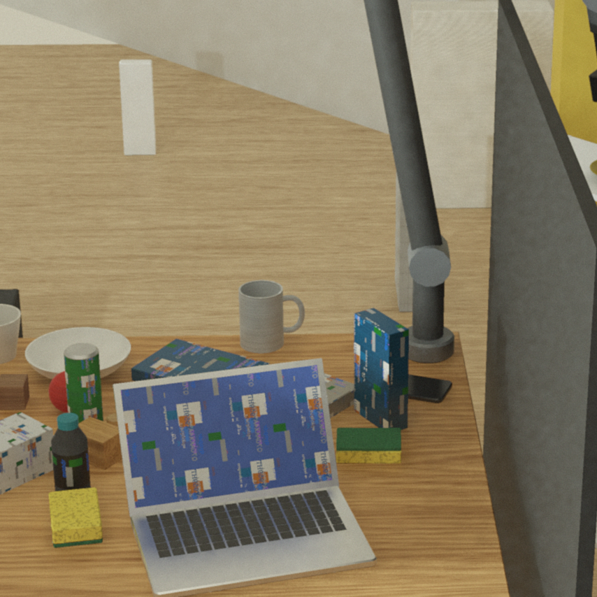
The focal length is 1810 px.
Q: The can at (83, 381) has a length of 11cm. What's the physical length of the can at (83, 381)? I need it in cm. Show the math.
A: Real span = 11.0 cm (given)
Answer: 11.0 cm
